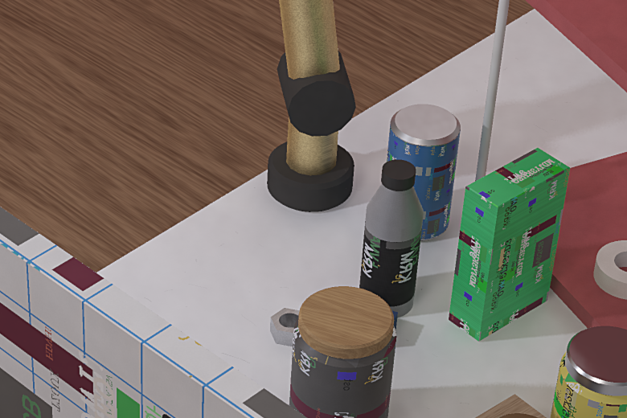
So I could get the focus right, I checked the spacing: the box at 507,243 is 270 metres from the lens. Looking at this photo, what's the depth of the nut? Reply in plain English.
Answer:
Depth: 1.79 metres.
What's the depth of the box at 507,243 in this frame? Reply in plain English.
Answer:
That 270 metres doesn't fit this picture. I'd estimate 1.74 metres.
